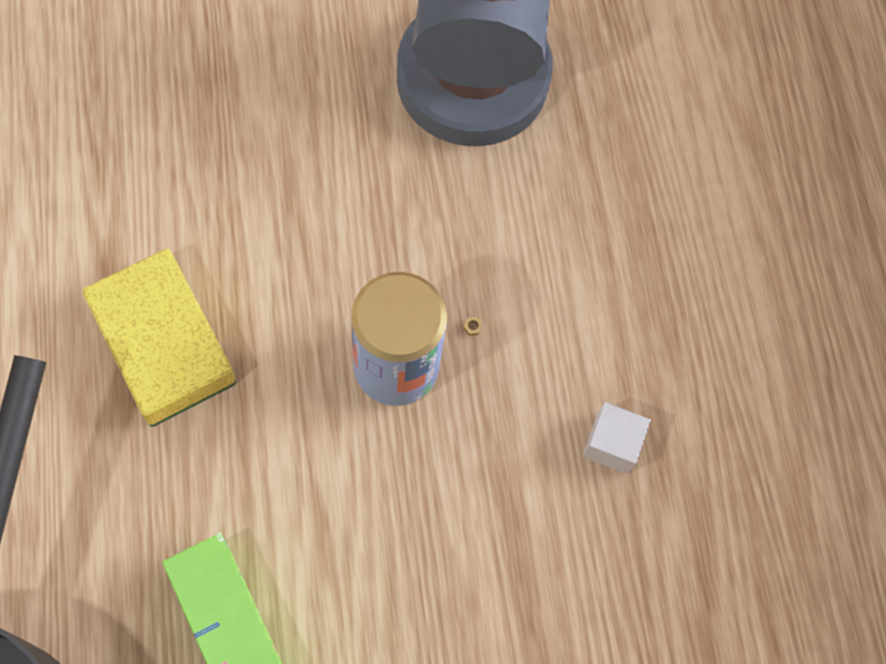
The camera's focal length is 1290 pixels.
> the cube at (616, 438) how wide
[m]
about 0.037 metres
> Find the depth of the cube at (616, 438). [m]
about 0.944 metres
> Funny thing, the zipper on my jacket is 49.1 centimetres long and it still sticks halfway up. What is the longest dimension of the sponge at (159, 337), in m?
about 0.118 metres
